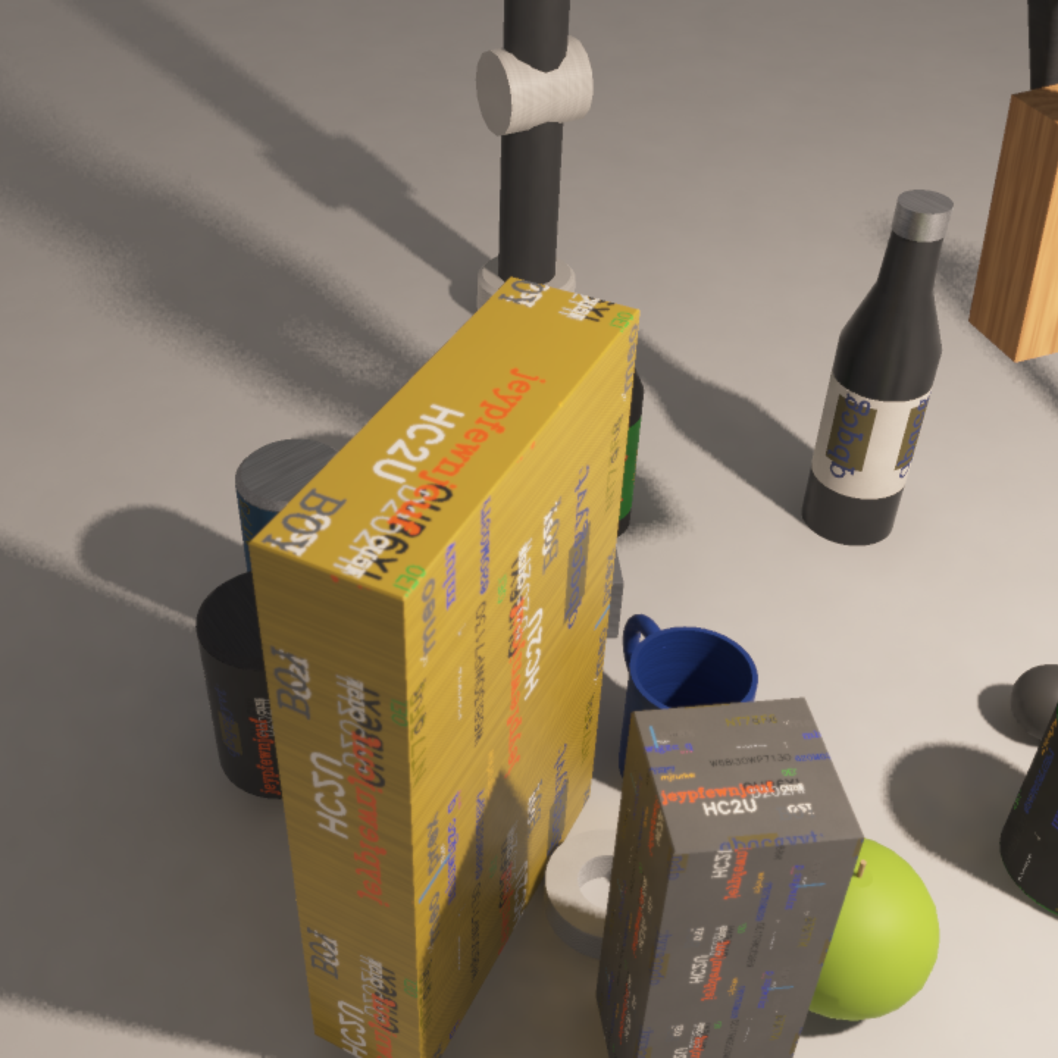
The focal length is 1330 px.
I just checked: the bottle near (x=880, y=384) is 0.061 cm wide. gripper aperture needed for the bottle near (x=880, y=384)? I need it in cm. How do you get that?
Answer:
0.061 cm can't be right, so I'll go by the picture.
Depth ≈ 79.9 cm
Endpoints: (836, 353), (934, 380)
Size in the image = √((934 − 836)² + (380 − 353)²) = 102 px
Actual size = depth × size in the image ÷ focal length = 79.9 × 102 ÷ 1330 = 6.1 cm
